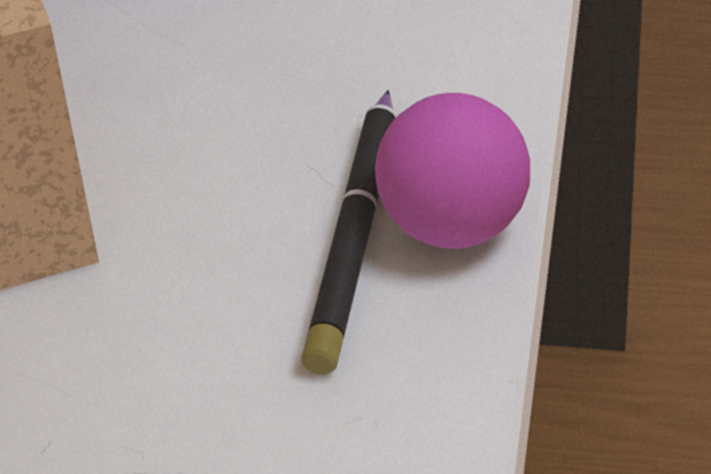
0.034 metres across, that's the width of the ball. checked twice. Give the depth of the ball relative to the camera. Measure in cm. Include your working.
Physical size ≈ 3.4 cm (given)
Opposite edges: (375, 170), (530, 170)
Size in pixels = 530 − 375 = 155 px
Focal length ≈ 1980 px
Depth = focal length × physical size / size in pixels = 1980 × 3.4 / 155 = 43.4 cm
